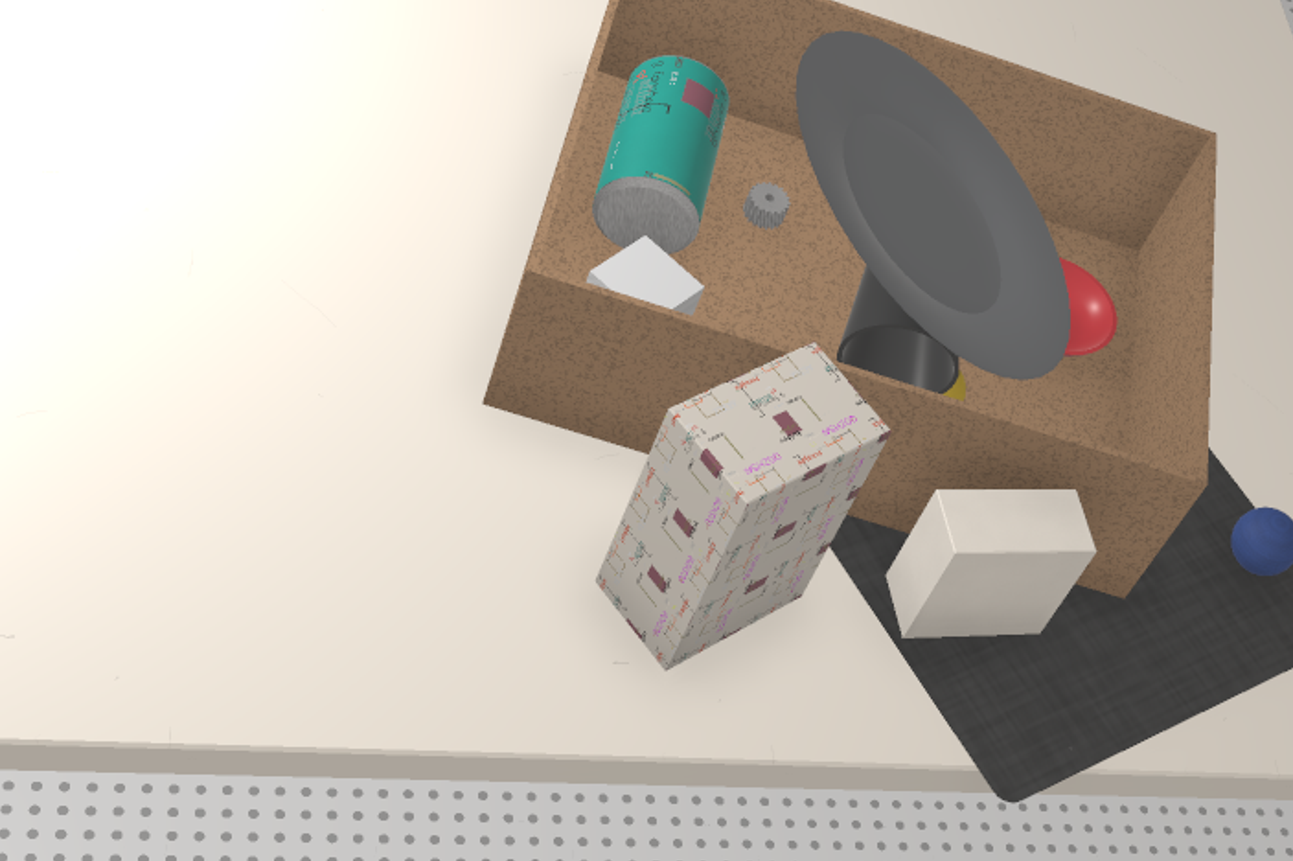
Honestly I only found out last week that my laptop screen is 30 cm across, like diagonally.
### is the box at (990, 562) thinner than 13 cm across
Yes

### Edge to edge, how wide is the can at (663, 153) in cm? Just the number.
6

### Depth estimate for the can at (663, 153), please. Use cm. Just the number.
142

